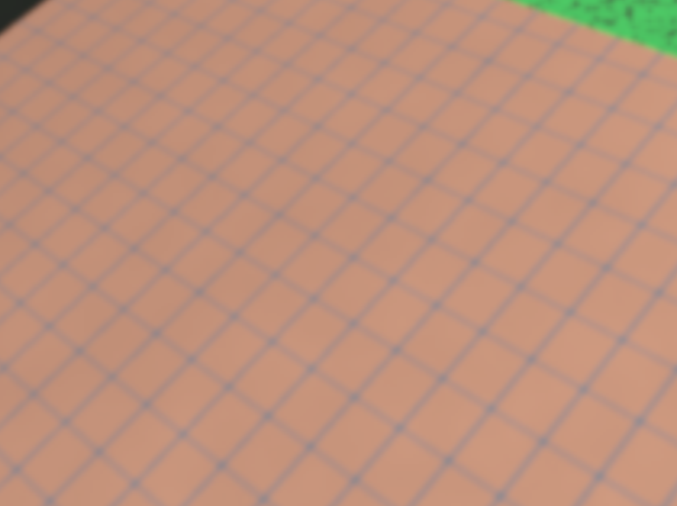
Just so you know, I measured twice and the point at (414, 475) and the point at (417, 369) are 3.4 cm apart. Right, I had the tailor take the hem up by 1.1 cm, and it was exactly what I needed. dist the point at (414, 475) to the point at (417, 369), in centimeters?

Using the given value, 3.4 cm.

